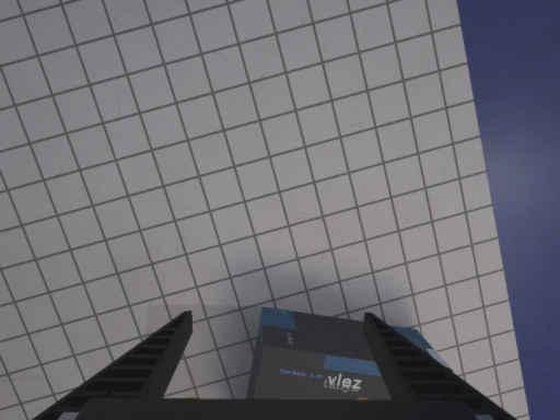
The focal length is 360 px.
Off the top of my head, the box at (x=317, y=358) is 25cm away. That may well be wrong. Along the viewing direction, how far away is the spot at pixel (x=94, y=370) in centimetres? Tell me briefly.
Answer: Approximately 33.2cm.
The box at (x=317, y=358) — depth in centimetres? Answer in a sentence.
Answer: That's 26.6cm.
